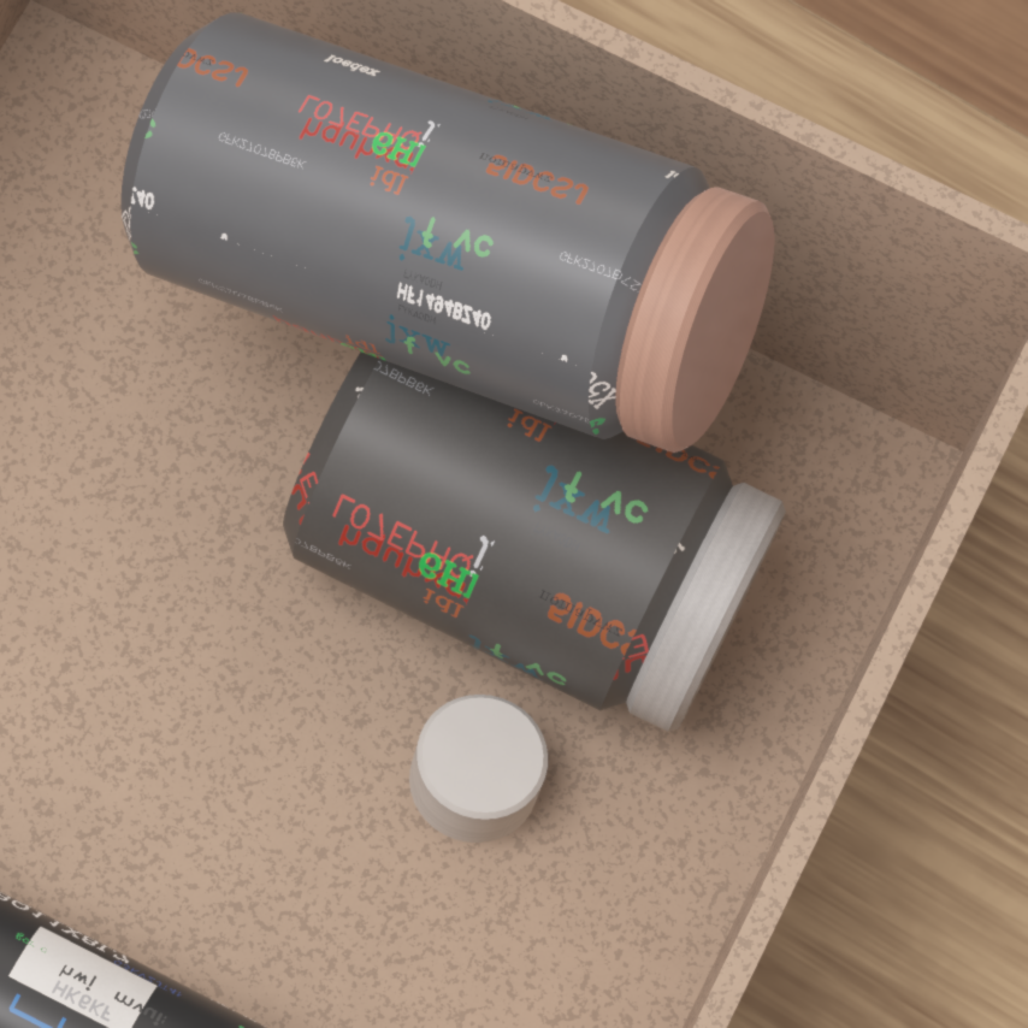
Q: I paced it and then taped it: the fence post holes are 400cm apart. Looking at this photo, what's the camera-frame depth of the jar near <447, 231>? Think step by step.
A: Actual size ≈ 16.2 cm
Edges: (134, 126), (752, 338)
Size in pixels = sqrt((752 - 134)^2 + (338 - 126)^2) = 653 px
Focal length ≈ 4620 px
Depth = focal length * actual size / size in pixels = 4620 * 16.2 / 653 = 114.6 cm
